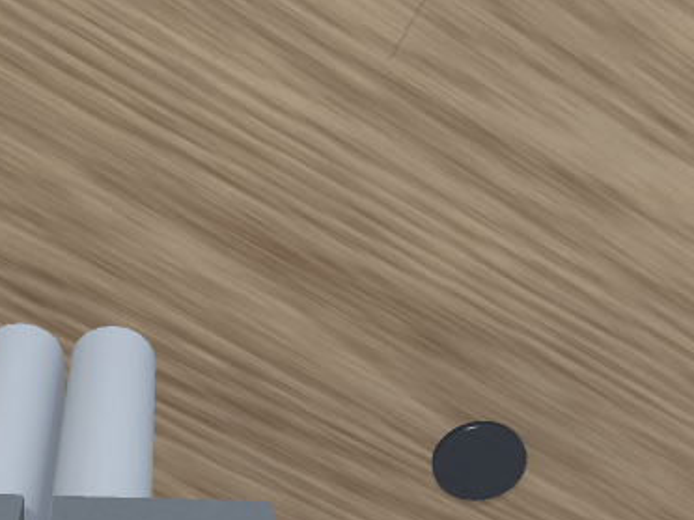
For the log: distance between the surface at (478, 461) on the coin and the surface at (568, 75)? 8.5 cm
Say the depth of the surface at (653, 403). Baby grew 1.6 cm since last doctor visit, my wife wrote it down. 25.5 cm
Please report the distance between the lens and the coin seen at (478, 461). 25.4 cm
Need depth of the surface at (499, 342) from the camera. 24.3 cm
